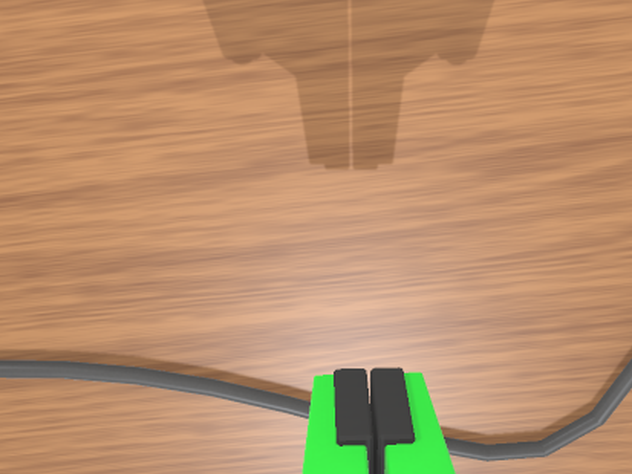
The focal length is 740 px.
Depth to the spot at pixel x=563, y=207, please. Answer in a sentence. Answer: The distance between the lens and the spot at pixel x=563, y=207 is 16.7 cm.
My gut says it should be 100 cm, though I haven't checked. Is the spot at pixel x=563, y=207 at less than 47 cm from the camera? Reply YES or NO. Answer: YES.
